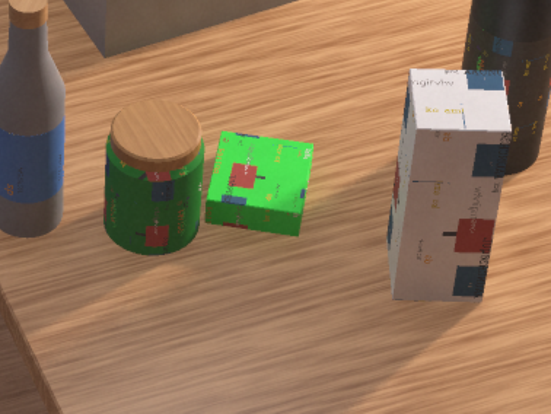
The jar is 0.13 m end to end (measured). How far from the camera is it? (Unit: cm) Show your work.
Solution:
Real span ≈ 13.0 cm (your figure)
Edges: (151, 254), (156, 100)
Apparent span = √((156 − 151)² + (254 − 100)²) = 154 px
Focal length ≈ 2610 px
Depth = focal length × real span / apparent span = 2610 × 13.0 / 154 = 220.3 cm
